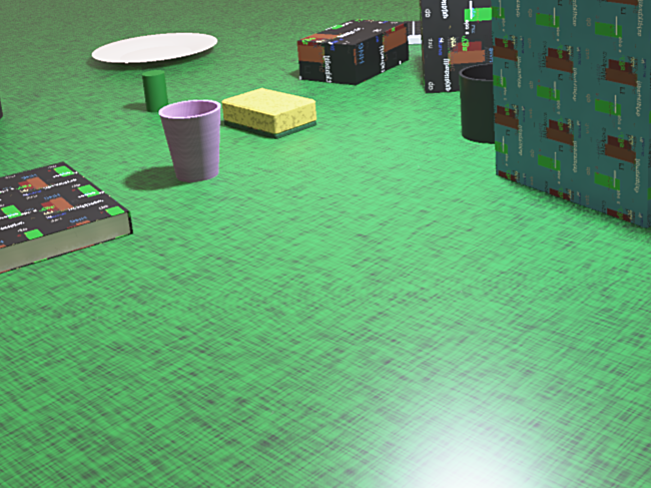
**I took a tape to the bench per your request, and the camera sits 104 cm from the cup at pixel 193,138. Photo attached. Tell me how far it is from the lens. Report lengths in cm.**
104 cm.

